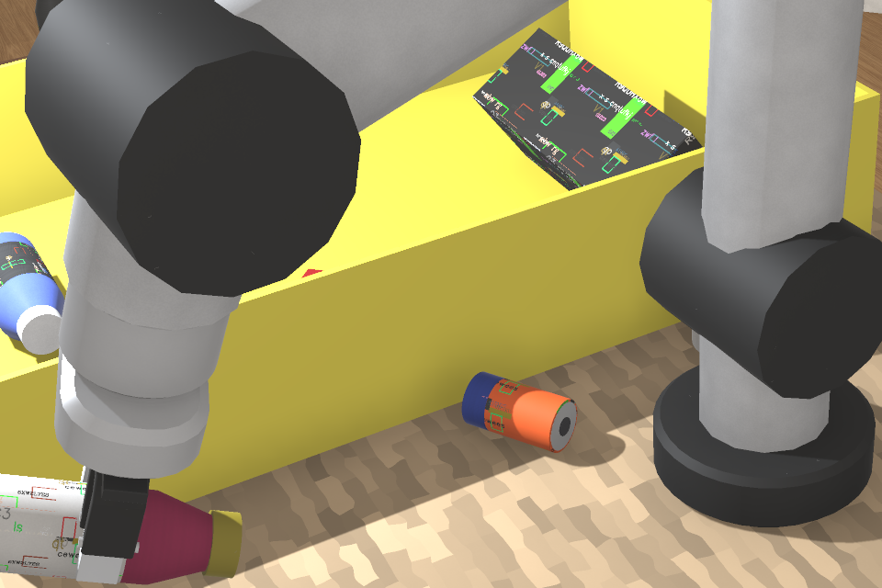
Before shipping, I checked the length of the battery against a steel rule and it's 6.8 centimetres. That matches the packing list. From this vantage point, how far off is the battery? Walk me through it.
True size = 6.8 cm (from the question)
Edge pixels: (465, 393), (573, 429)
Apparent size = √((573 - 465)² + (429 - 393)²) = 114 px
Focal length ≈ 1690 px
Distance from the camera = focal length × true size / apparent size = 1690 × 6.8 / 114 = 100.8 cm
